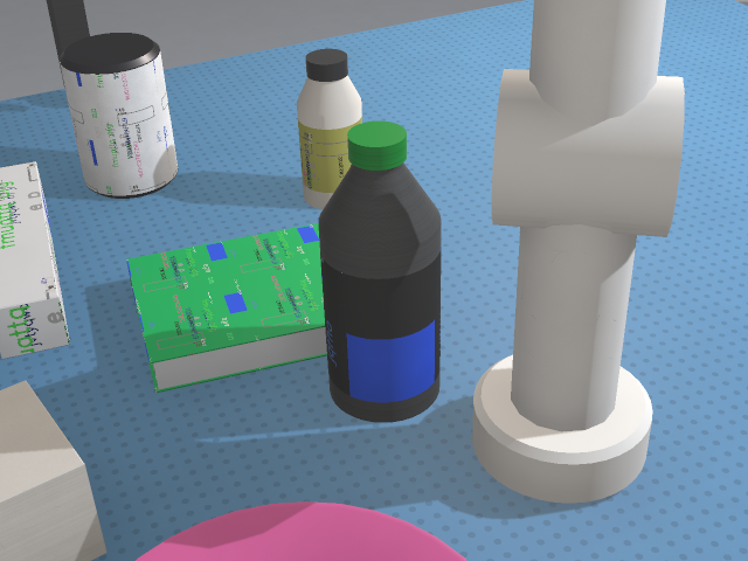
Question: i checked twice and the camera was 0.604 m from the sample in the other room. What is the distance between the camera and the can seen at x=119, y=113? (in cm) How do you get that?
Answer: Real size ≈ 7.2 cm
Opposite edges: (72, 125), (167, 106)
Apparent size = sqrt((167 - 72)^2 + (125 - 106)^2) = 97 px
Focal length ≈ 1050 px
Depth = focal length * real size / apparent size = 1050 * 7.2 / 97 = 77.9 cm
